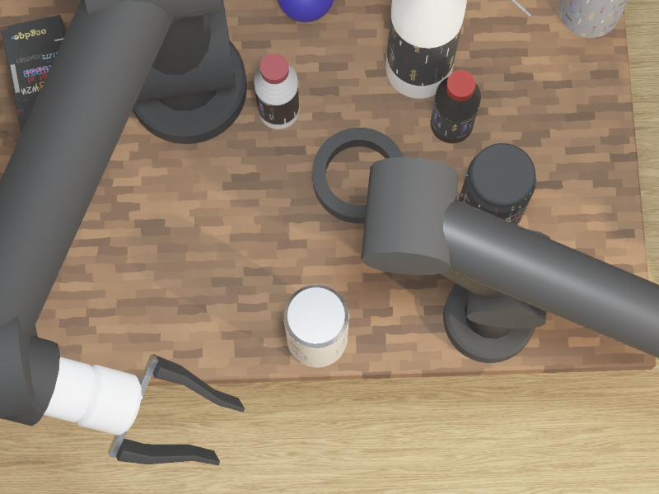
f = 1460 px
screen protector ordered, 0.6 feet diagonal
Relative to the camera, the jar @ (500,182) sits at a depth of 4.9 feet.
